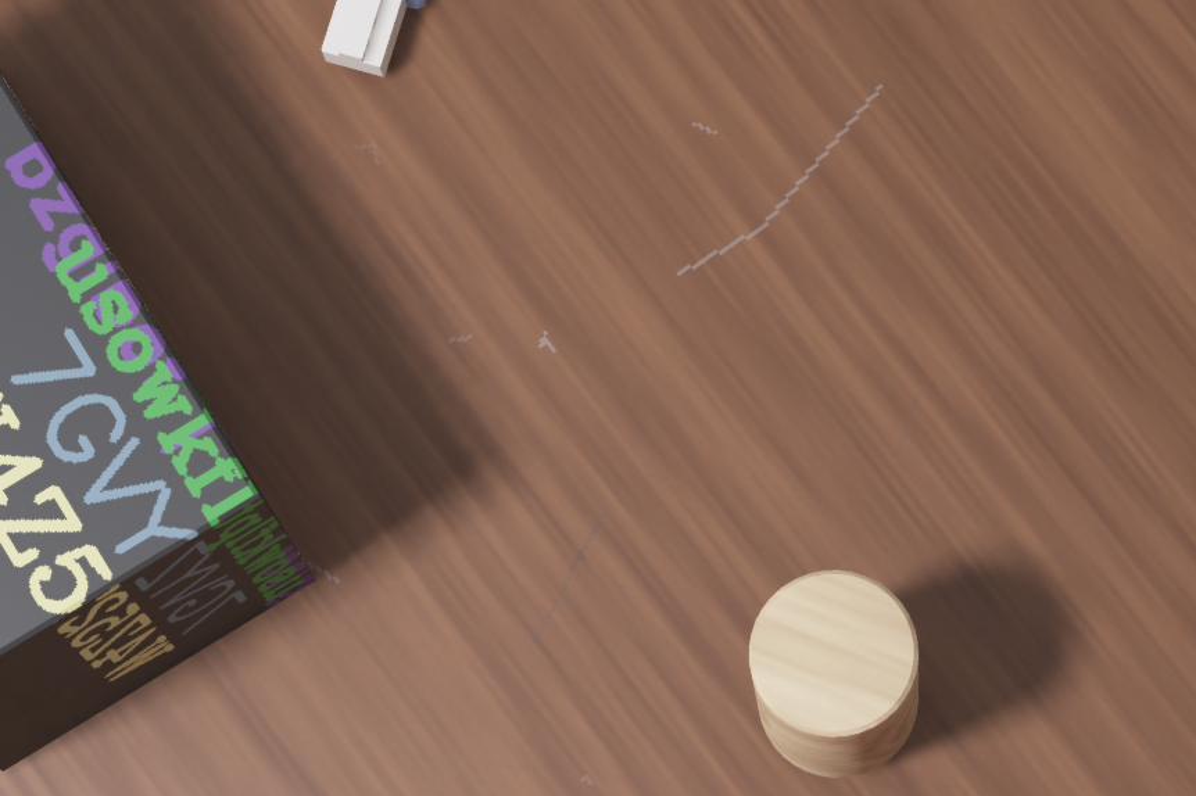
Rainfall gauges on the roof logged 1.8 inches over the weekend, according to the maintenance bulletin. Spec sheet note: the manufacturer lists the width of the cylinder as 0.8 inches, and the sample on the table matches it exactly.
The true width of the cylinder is 0.8 inches.
